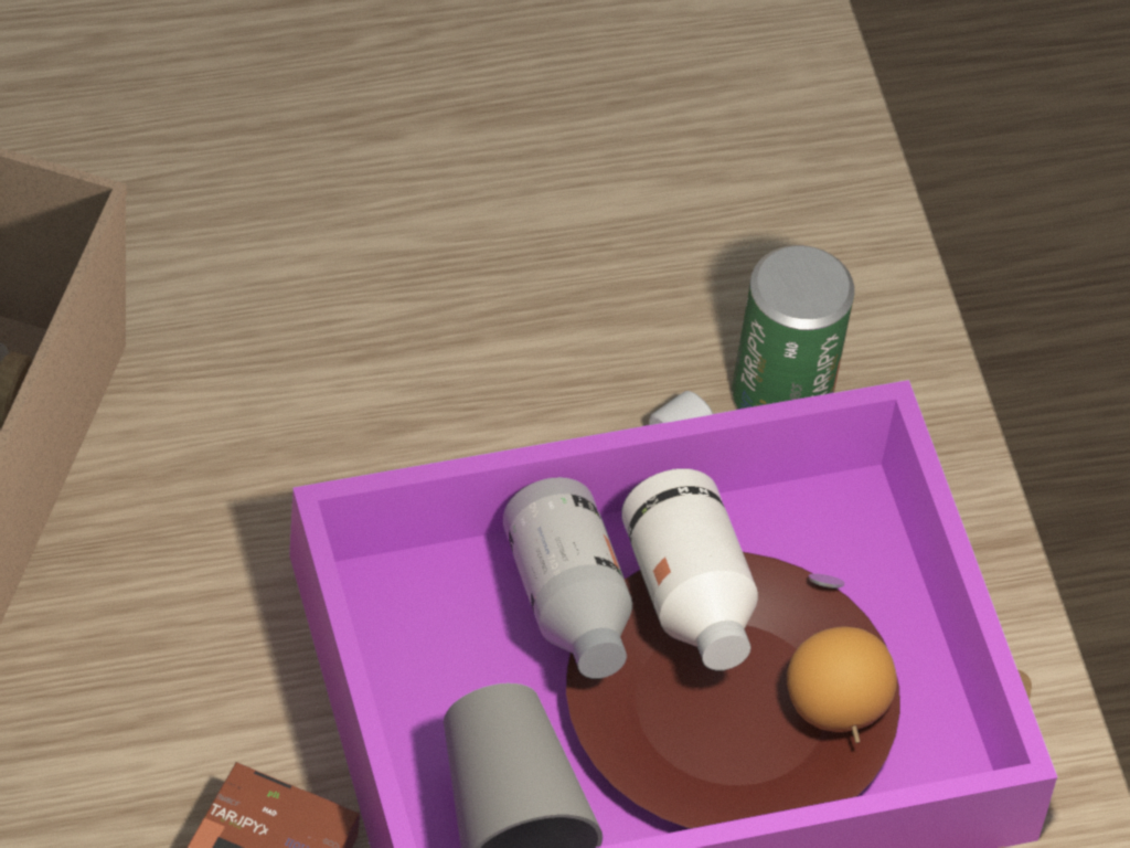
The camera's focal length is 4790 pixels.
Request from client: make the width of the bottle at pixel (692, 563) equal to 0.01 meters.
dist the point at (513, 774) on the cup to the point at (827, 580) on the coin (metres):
0.27
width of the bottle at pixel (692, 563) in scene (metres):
0.06
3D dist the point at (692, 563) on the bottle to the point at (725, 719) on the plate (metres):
0.11
